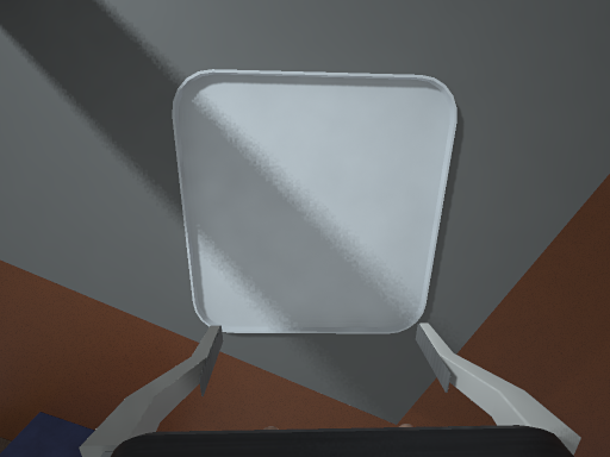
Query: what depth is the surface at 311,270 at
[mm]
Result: 300
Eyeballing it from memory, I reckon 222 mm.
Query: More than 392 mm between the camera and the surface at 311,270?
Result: no
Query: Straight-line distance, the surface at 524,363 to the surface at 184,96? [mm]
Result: 1433
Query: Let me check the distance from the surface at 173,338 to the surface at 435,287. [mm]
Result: 1019
